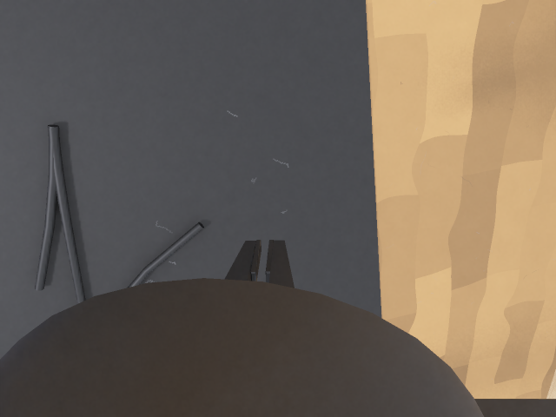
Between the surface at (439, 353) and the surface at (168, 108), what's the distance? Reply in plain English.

Estimated: 0.321 metres.

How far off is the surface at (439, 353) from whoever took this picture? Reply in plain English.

About 0.328 metres.

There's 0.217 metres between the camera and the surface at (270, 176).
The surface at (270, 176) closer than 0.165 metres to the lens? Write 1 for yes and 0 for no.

0

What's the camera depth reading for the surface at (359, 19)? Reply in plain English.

Depth: 0.188 metres.

